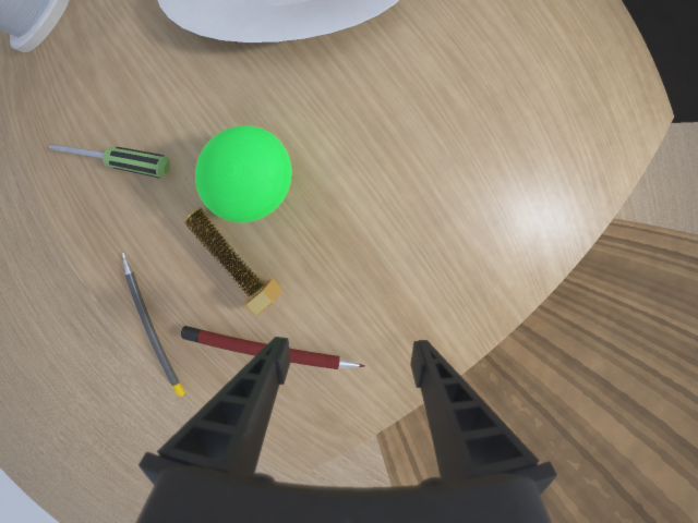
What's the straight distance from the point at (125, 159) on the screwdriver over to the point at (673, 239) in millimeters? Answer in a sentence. It comes to 881 millimeters.
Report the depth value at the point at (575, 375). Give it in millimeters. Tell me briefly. 368 millimeters.
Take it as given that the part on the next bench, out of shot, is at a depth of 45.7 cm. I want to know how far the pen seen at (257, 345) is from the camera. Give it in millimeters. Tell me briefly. 202 millimeters from the camera.
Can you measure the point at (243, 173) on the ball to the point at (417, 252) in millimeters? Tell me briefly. About 134 millimeters apart.
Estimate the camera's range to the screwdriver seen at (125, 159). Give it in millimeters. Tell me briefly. Looks like 152 millimeters.
